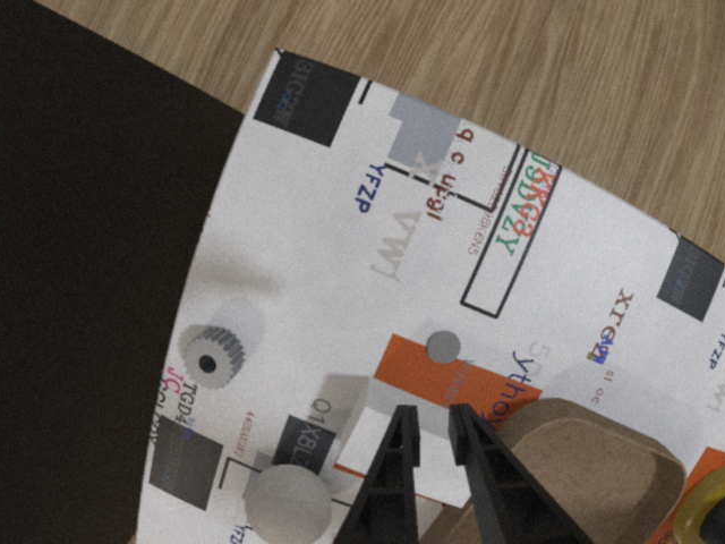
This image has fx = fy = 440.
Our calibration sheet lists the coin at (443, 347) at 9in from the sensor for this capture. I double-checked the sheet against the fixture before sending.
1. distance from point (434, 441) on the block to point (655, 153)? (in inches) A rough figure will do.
45in
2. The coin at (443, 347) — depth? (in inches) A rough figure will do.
9in
